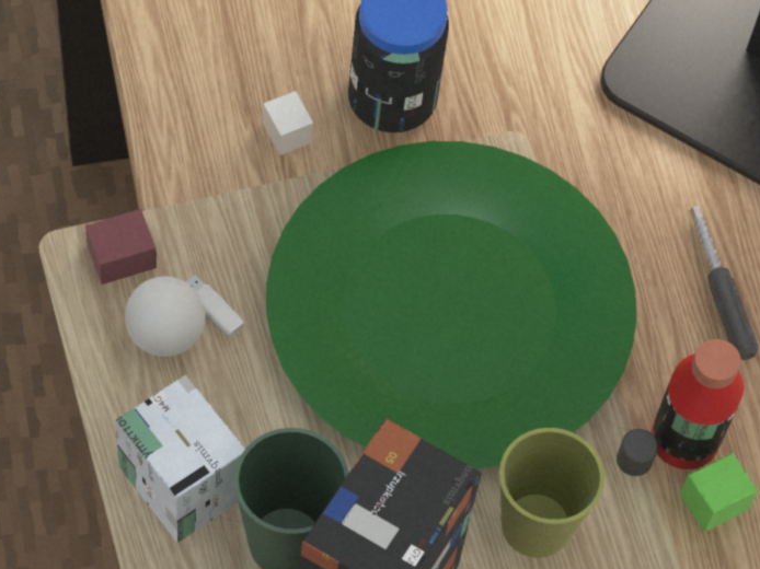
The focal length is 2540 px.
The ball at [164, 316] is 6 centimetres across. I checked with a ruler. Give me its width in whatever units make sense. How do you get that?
Real size ≈ 6.0 cm (given)
So the width is 6.0 cm.
